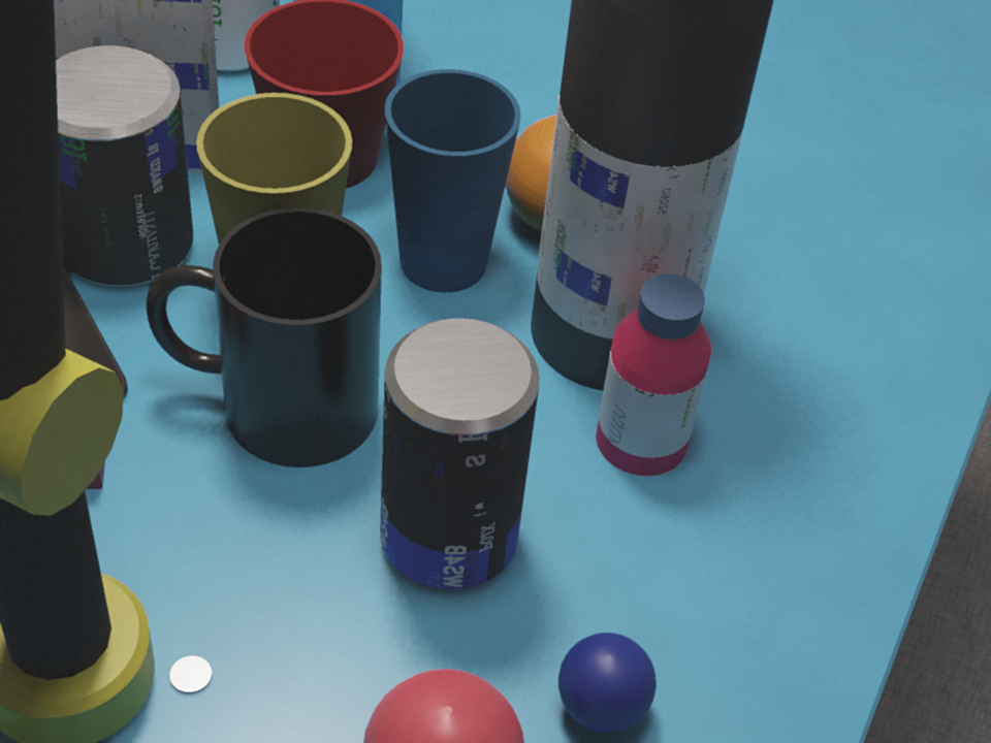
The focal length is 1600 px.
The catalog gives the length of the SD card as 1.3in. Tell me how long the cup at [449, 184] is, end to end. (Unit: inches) 4.7
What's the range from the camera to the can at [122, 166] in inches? 31.4
